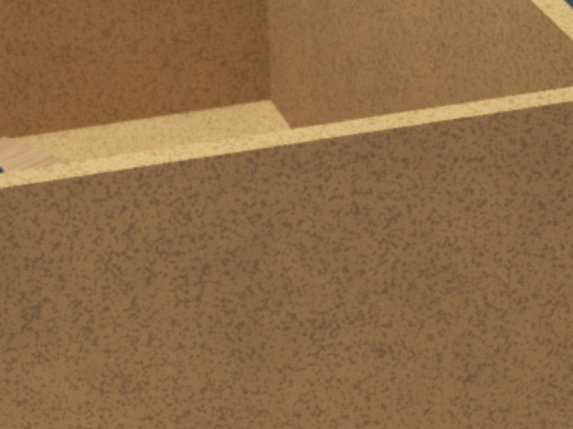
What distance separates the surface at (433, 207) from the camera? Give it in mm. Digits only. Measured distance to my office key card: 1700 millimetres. 811
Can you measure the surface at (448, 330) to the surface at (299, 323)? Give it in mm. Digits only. 49
